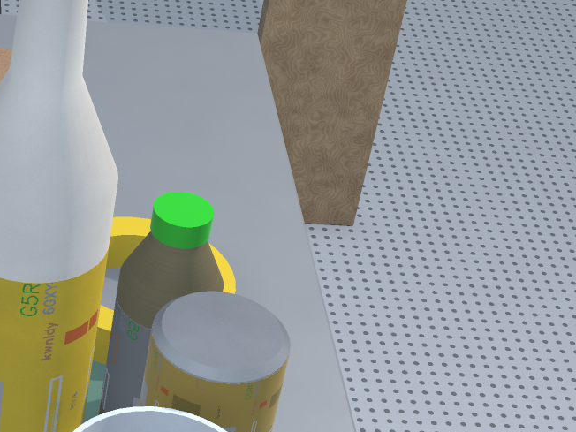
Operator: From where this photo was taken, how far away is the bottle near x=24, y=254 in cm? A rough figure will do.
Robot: about 81 cm
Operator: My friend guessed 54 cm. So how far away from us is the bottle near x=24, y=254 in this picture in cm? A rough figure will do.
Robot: about 81 cm
